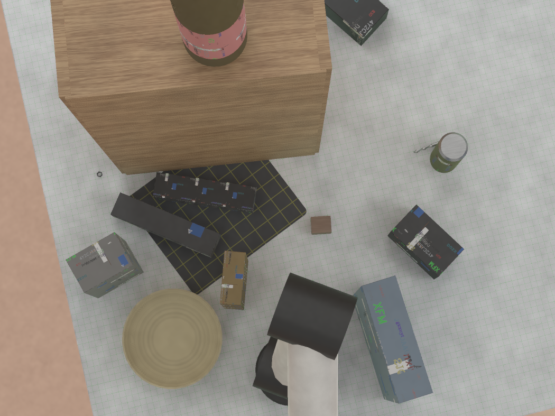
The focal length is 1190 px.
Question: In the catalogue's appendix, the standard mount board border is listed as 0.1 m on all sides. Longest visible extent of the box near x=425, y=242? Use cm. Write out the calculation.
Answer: Depth ≈ 215.2 cm
Endpoints: (401, 220), (449, 264)
Size in pixels = sqrt((449 - 401)^2 + (264 - 220)^2) = 65 px
Real size = depth * size in pixels / focal length = 215.2 * 65 / 1190 = 11.8 cm
